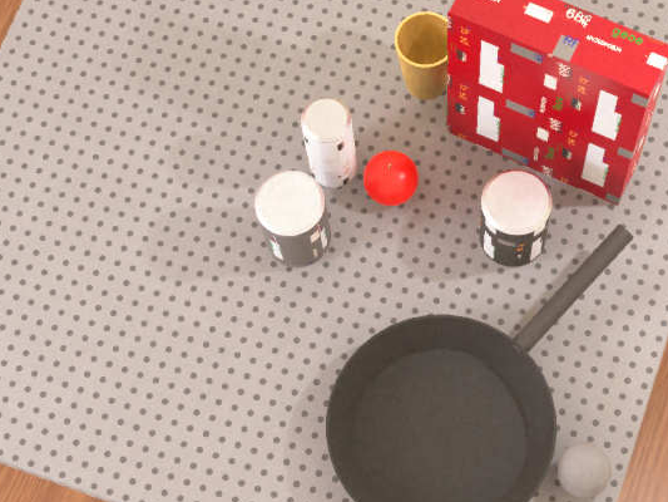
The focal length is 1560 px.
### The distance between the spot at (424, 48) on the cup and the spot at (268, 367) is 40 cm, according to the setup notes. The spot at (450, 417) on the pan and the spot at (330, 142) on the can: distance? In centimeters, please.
I get 32 cm.

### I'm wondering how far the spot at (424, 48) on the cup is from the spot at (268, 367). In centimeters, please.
Using the given value, 40 cm.

